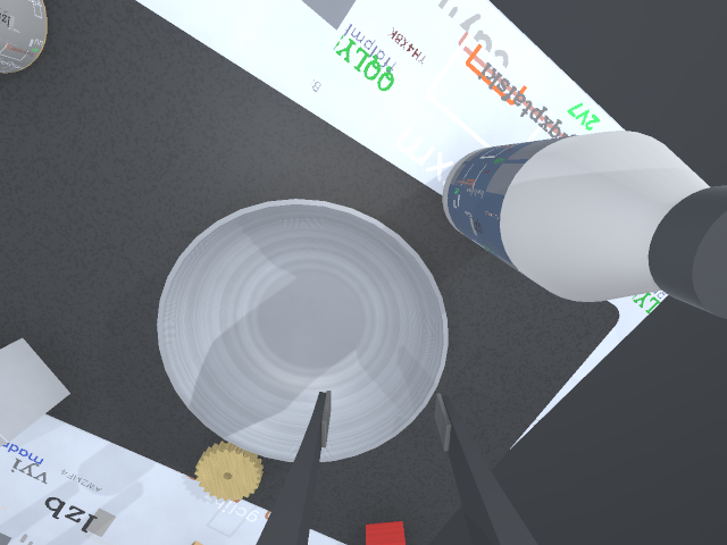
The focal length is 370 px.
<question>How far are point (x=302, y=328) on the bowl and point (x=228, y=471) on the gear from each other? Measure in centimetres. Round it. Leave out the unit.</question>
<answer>14</answer>
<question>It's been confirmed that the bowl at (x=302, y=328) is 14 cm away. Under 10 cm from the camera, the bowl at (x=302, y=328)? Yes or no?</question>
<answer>No</answer>
